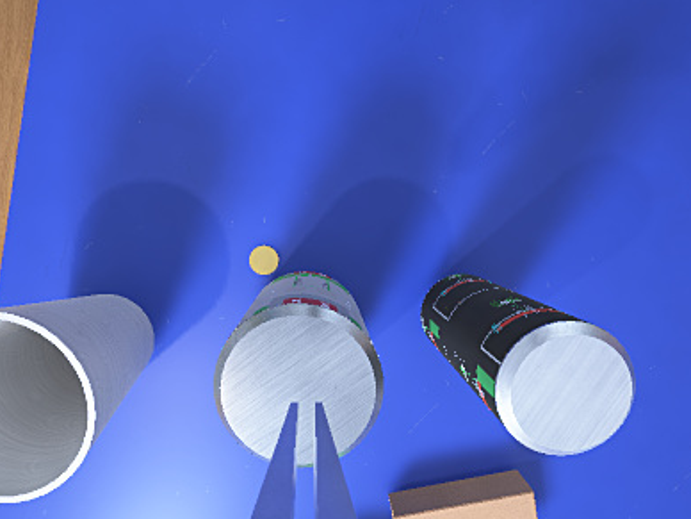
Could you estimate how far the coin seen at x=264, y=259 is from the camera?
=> approx. 29.1 cm
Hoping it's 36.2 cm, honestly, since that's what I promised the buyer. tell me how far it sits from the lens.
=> approx. 29.1 cm
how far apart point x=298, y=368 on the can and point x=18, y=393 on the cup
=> approx. 17.4 cm
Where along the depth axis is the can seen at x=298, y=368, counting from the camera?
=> approx. 18.9 cm
